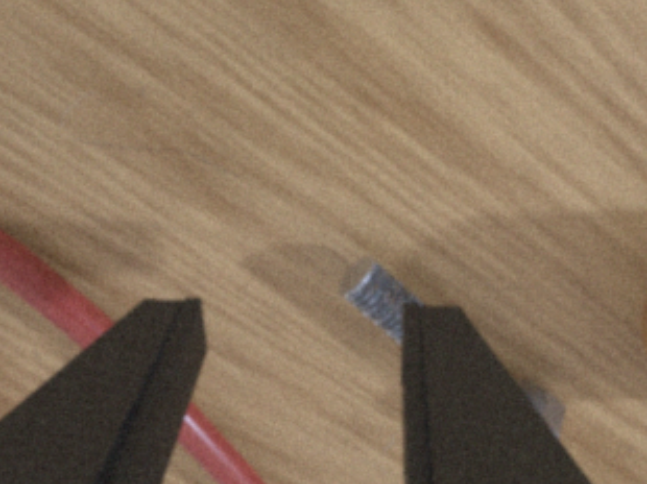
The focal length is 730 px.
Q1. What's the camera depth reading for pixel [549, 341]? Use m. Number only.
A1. 0.128

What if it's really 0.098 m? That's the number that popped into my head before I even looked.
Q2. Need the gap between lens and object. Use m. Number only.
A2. 0.128

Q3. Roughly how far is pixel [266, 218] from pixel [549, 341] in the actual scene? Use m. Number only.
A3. 0.055

